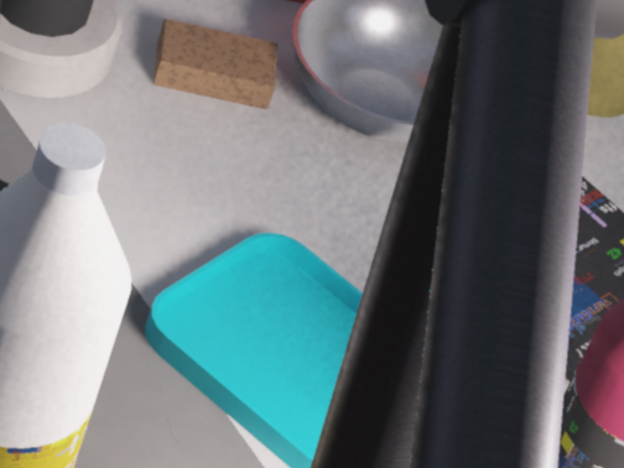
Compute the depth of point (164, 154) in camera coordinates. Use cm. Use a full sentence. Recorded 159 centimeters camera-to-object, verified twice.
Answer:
The distance from the camera to point (164, 154) is 159 centimeters.
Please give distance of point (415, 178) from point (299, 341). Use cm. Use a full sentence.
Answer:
The segment joining point (415, 178) and point (299, 341) has a length of 51 centimeters.
